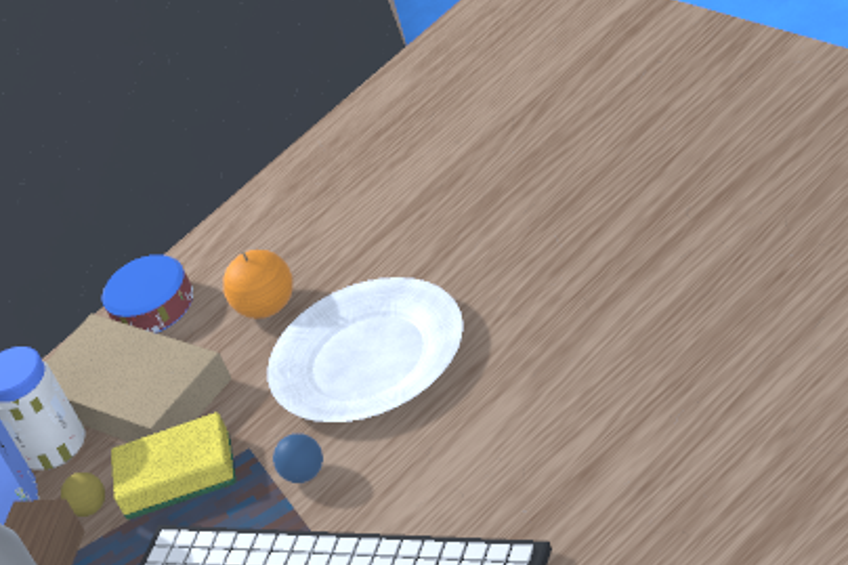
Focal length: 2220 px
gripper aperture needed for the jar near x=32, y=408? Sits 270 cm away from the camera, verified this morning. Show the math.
Depth ≈ 270.0 cm (given)
Endpoints: (5, 424), (61, 390)
Apparent size = √((61 - 5)² + (424 - 390)²) = 66 px
Real size = depth · apparent size / focal length = 270.0 · 66 / 2220 = 8.0 cm
